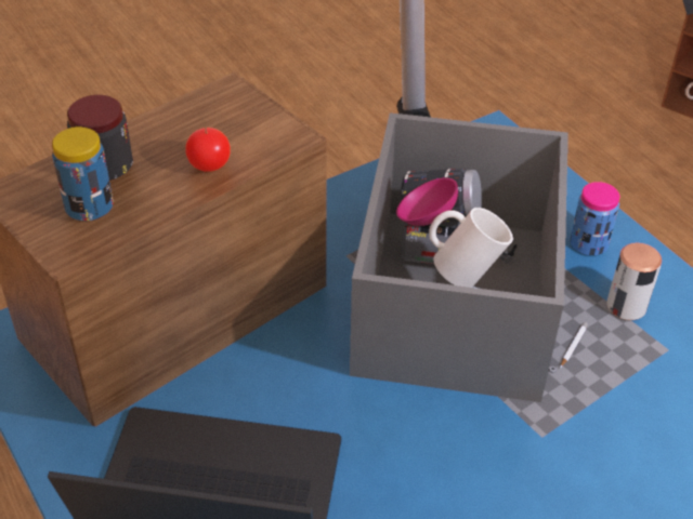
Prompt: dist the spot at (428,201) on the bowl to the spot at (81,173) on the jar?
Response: 58 cm

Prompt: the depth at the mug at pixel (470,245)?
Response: 159 cm

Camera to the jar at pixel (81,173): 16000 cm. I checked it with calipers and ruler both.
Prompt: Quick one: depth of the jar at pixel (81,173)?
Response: 16000 cm can't be right. It looks like about 138 cm.

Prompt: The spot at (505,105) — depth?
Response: 359 cm

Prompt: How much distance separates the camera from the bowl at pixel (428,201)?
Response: 171 cm

